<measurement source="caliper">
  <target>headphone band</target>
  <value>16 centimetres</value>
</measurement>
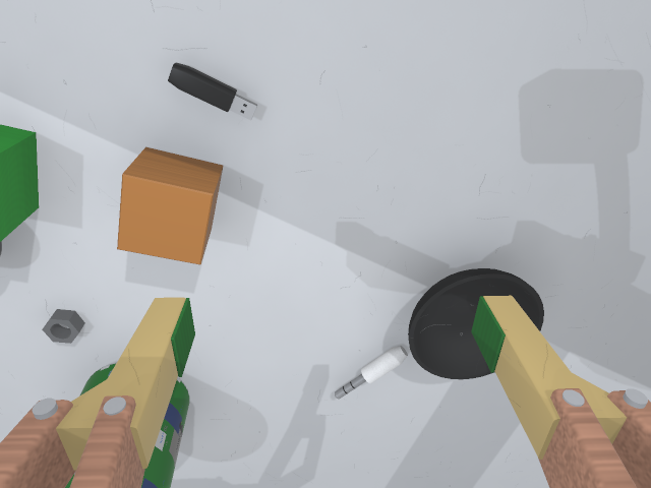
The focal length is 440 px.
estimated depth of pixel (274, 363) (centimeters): 32.4
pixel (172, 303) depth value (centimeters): 13.3
